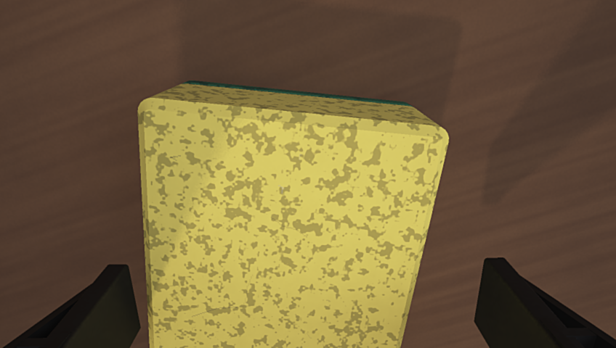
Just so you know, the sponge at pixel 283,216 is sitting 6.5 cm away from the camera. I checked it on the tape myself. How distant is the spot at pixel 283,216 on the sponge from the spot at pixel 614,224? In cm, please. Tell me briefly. 8.3 centimeters
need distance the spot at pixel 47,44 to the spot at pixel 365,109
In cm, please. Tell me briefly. I get 6.5 centimeters.
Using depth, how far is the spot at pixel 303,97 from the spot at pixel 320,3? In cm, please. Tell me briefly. Straight line: 1.9 centimeters.
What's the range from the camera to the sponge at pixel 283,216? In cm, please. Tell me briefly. It's 6.5 centimeters.
